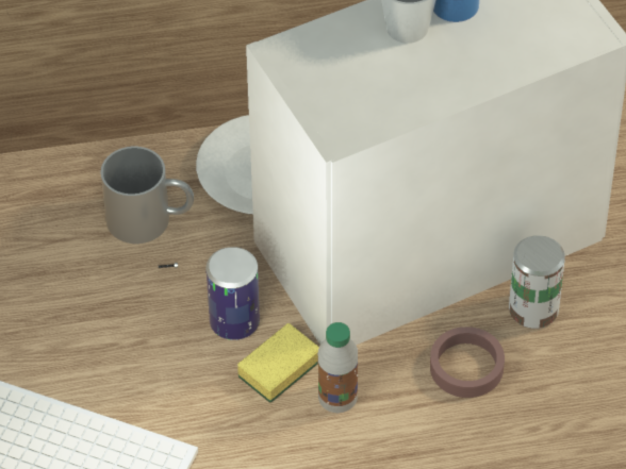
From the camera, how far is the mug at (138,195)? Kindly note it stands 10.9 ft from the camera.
10.9 ft.
